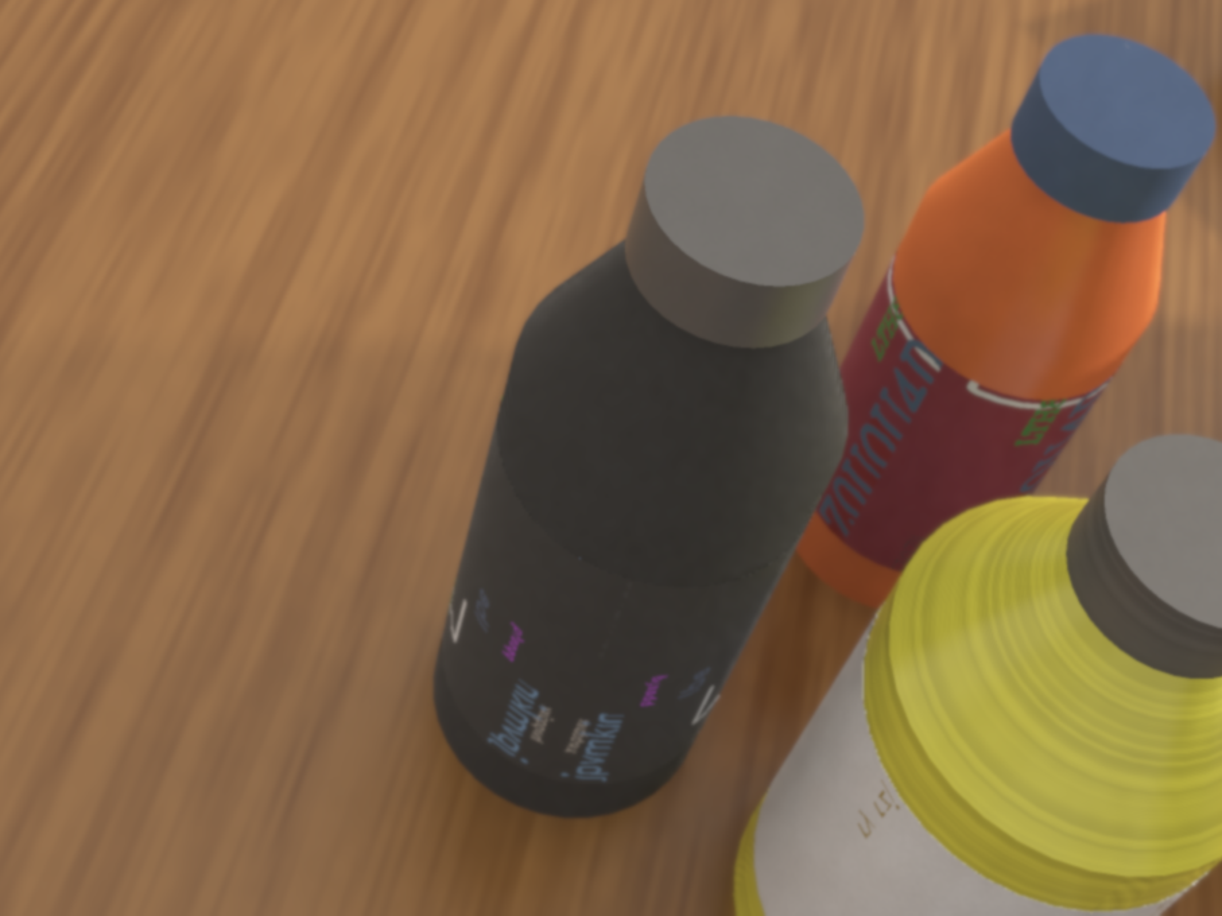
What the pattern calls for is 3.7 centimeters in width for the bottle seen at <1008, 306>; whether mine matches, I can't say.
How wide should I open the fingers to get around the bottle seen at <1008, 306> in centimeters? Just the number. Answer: 4.4
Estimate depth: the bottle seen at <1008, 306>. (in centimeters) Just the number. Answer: 30.9
